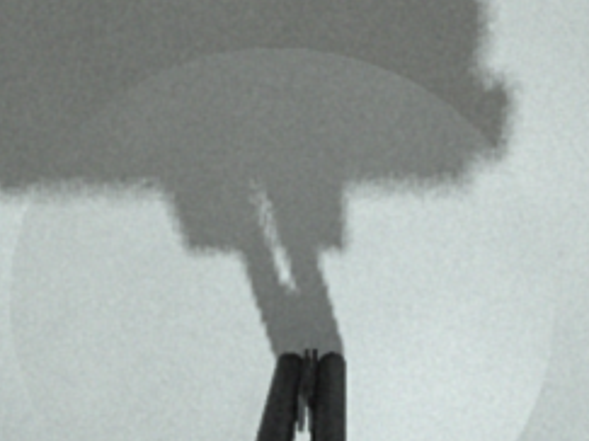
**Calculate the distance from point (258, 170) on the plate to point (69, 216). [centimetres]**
5.2

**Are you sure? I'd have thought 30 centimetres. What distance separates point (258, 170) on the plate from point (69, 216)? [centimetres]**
5.2

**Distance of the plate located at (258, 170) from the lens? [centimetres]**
12.6

